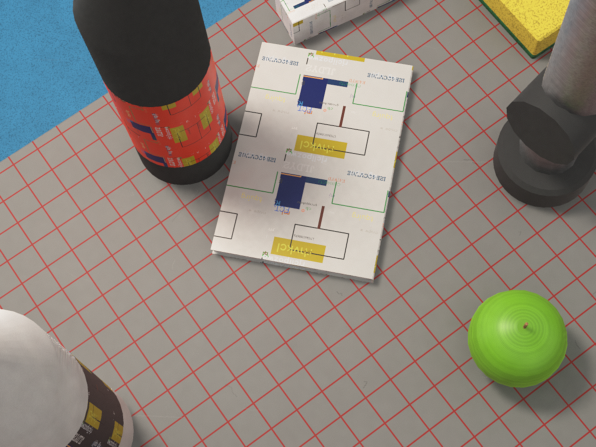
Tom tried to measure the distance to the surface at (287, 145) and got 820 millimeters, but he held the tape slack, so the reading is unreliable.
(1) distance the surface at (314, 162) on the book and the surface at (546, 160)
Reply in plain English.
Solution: A straight line from the surface at (314, 162) on the book to the surface at (546, 160) would be 202 millimeters long.
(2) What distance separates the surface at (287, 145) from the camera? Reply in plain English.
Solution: Along the camera's viewing axis, the surface at (287, 145) is 903 millimeters out.
